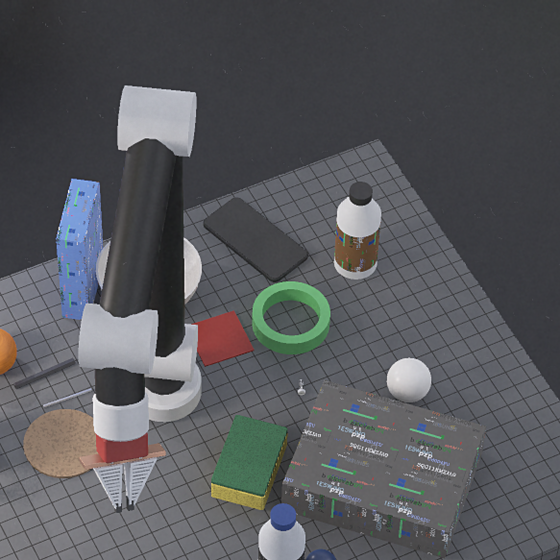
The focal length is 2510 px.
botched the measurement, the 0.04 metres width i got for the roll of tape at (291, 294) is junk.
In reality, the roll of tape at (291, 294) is 0.1 metres wide.
